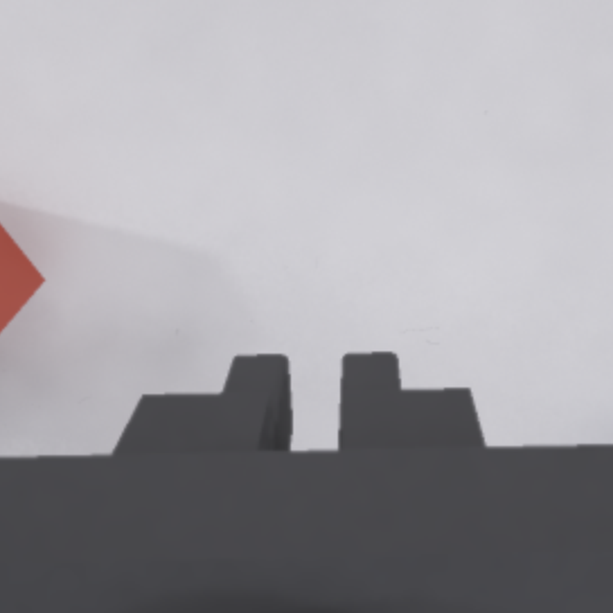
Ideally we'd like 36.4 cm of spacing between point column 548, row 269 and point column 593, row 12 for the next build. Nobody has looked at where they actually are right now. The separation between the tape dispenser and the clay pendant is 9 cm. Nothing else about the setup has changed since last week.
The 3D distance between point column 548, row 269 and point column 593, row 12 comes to 7.1 cm.
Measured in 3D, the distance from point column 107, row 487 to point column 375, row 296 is 15.1 cm.
